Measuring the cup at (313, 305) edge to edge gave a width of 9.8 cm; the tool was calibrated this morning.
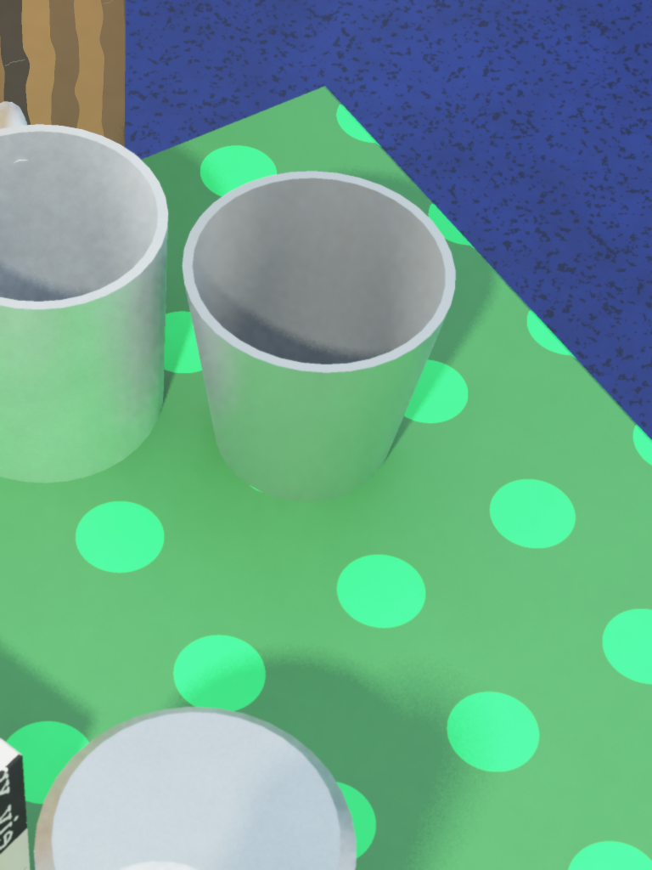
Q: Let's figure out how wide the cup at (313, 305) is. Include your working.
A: Actual size ≈ 9.8 cm, as given
There's nothing to calculate: the width is 9.8 cm.
